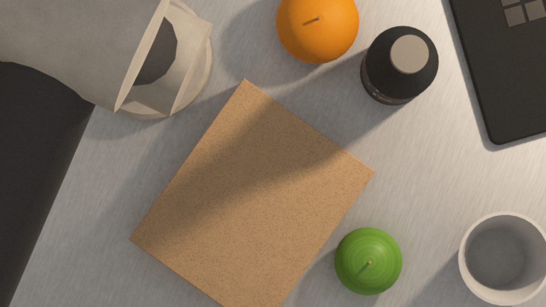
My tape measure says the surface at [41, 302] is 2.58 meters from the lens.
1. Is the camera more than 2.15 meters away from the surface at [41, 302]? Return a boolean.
True
